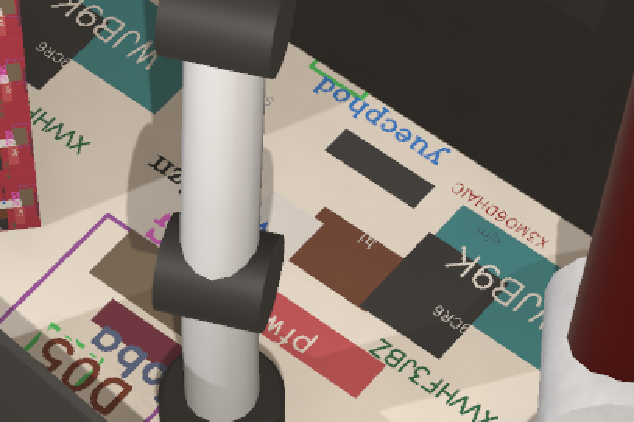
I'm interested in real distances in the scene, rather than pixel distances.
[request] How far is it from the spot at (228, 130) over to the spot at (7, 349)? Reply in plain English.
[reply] The Euclidean distance from the spot at (228, 130) to the spot at (7, 349) measures 23 centimetres.
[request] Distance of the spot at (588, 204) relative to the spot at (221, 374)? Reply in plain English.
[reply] From the spot at (221, 374) to the spot at (588, 204) it is 113 centimetres.
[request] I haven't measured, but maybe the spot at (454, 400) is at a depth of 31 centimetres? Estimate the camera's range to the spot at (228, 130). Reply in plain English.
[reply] The depth at the spot at (228, 130) is 222 centimetres.
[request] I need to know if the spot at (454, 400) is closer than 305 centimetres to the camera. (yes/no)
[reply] Yes
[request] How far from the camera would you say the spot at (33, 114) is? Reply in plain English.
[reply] Along the camera's viewing axis, the spot at (33, 114) is 265 centimetres out.
